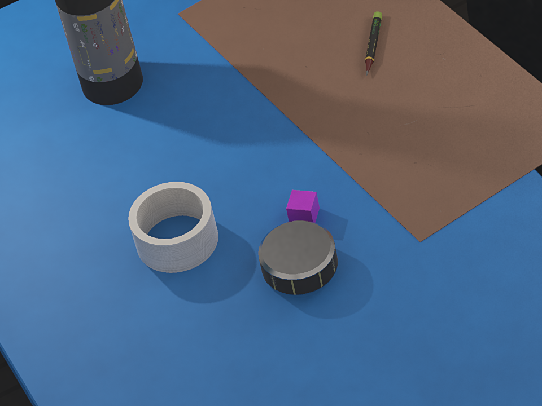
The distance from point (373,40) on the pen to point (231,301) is 0.41 meters.
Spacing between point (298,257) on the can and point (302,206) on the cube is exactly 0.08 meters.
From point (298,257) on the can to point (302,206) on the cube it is 0.08 meters.
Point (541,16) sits 2.88 meters from the camera.
